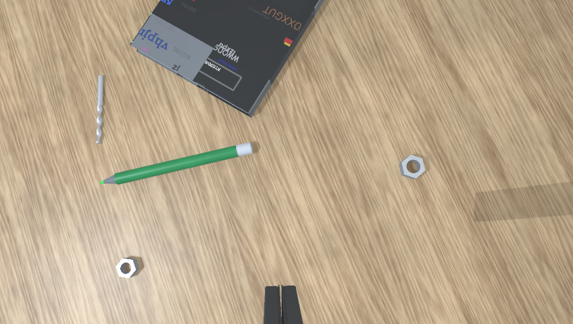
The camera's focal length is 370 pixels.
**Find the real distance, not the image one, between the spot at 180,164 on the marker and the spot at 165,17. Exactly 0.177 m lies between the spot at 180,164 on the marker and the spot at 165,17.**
0.177 m

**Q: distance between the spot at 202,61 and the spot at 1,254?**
0.319 m

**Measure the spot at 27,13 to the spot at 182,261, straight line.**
0.37 m

